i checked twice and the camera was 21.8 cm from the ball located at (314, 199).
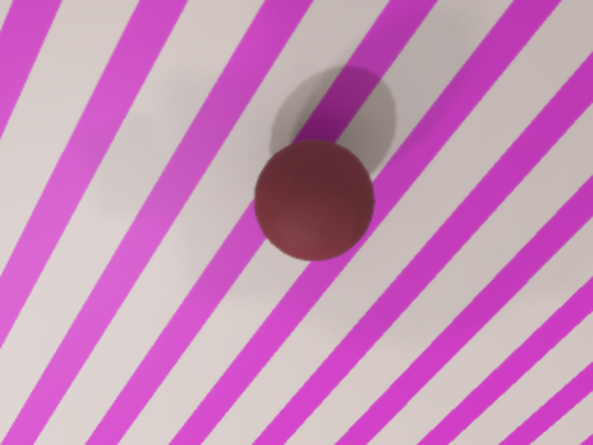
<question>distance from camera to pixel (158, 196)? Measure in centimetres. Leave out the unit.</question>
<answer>25.3</answer>
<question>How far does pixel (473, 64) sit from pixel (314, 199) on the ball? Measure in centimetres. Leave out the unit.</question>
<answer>5.9</answer>
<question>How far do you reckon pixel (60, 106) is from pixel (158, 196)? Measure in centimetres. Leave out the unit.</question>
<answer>3.8</answer>
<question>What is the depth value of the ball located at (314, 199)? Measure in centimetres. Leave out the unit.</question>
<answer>21.8</answer>
